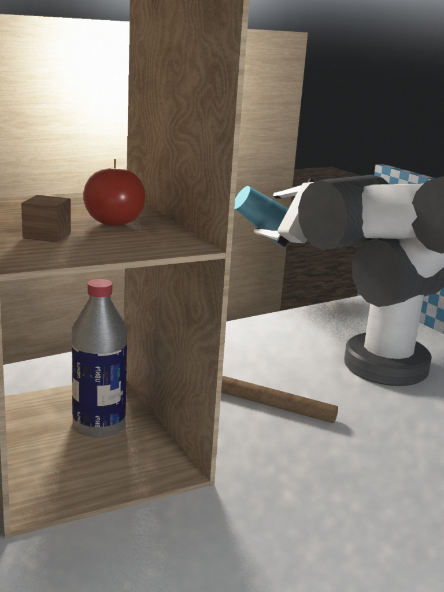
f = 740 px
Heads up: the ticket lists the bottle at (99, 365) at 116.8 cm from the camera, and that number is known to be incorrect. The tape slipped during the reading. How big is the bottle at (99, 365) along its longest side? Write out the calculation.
Distance from the camera ~ 92.2 cm
Edge pixels: (99, 279), (99, 437)
Size in pixels = 437 - 279 = 158 px
Actual size = distance from the camera * size in pixels / focal length = 92.2 * 158 / 740 = 19.7 cm
